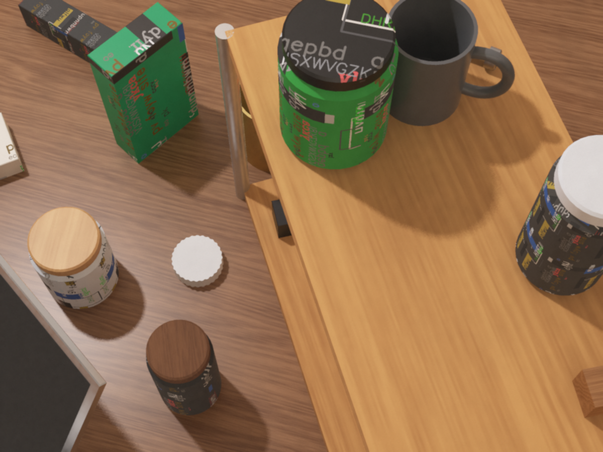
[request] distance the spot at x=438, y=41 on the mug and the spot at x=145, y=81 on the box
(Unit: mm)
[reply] roughly 357 millimeters
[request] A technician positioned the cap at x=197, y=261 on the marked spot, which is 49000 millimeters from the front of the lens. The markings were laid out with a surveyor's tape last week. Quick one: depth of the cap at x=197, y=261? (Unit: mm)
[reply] It looks closer to 1047 millimeters, so I'd double-check that 49000 millimeters.
